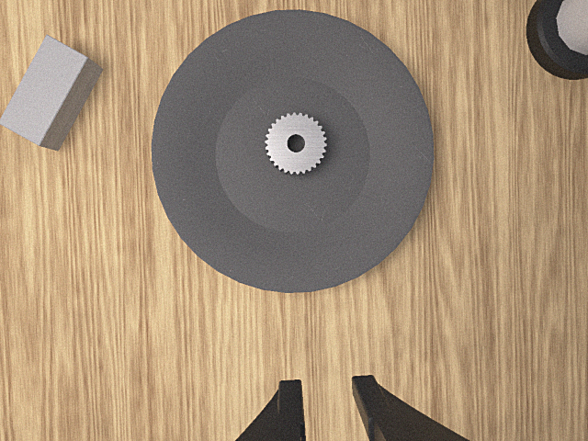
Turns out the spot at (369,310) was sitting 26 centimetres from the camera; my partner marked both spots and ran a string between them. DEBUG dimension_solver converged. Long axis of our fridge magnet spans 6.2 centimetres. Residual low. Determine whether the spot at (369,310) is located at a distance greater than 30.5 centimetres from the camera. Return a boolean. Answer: False
